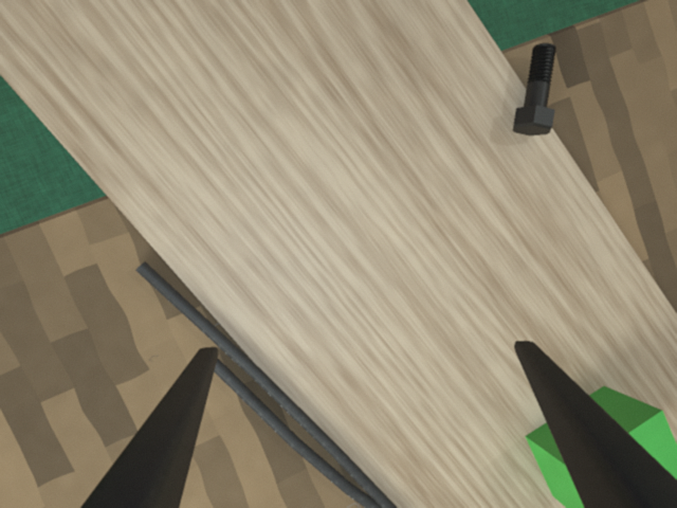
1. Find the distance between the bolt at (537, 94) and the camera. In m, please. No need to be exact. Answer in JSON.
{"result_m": 0.24}
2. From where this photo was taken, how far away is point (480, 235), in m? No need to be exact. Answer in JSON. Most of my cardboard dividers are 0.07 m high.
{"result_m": 0.25}
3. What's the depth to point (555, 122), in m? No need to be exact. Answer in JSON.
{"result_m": 0.26}
